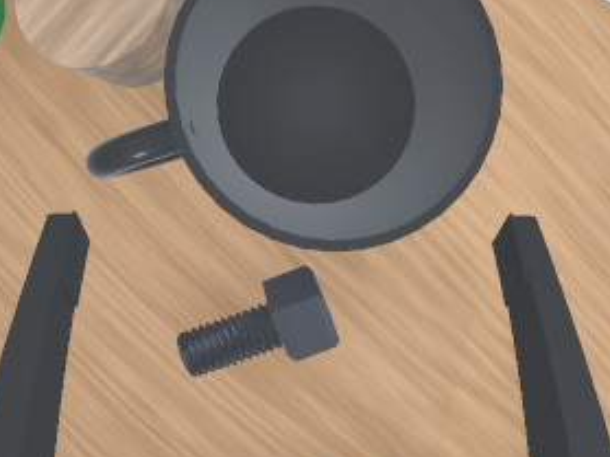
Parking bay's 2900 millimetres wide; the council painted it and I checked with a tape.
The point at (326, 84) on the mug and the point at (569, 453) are 169 millimetres apart.
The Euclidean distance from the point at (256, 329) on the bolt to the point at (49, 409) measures 114 millimetres.
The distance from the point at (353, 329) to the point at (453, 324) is 44 millimetres.
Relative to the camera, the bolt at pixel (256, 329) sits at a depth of 226 millimetres.
